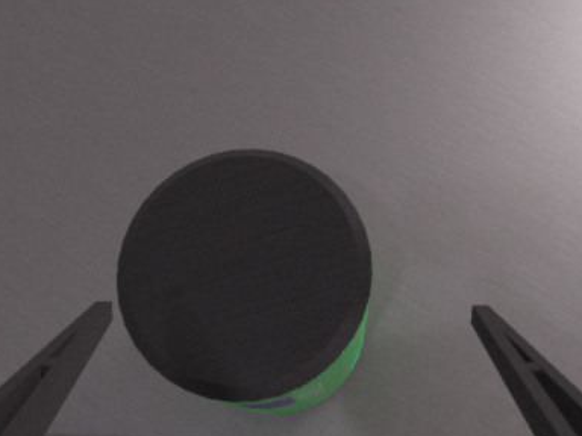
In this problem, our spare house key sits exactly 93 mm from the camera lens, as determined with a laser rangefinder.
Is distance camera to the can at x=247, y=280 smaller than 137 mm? no
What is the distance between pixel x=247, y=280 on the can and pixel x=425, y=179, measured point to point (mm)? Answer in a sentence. A string stretched from pixel x=247, y=280 on the can to pixel x=425, y=179 would measure 146 mm.
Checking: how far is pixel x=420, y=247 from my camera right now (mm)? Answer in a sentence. Pixel x=420, y=247 is at a depth of 304 mm.
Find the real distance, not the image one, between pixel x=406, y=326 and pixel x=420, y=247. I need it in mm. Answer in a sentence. The 3D distance between pixel x=406, y=326 and pixel x=420, y=247 comes to 35 mm.
